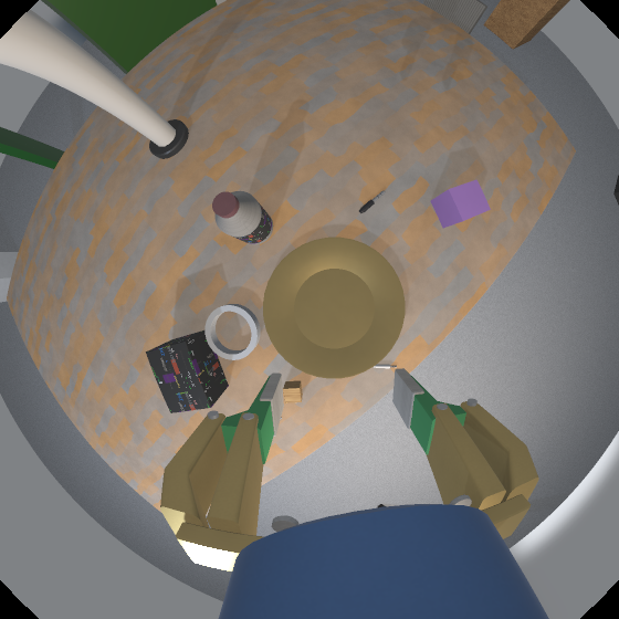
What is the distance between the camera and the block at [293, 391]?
423 millimetres
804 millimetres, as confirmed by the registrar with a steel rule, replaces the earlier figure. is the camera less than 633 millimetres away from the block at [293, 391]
no
